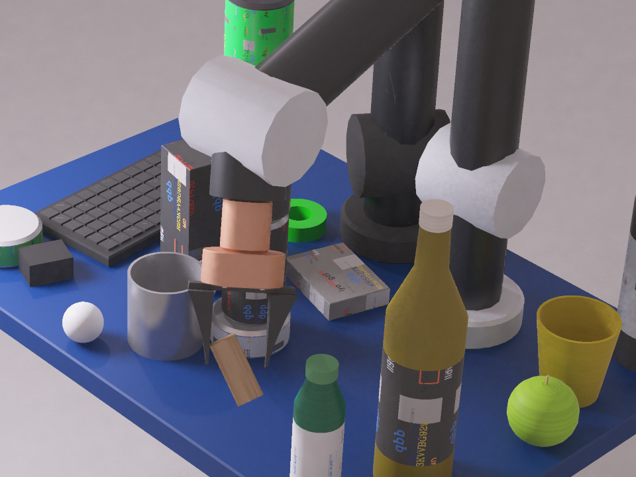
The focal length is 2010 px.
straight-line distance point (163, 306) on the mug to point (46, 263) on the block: 0.2 m
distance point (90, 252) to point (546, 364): 0.54 m
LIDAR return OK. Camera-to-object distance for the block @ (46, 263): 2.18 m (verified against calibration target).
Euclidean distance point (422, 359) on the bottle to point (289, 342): 0.32 m
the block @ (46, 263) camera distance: 2.18 m
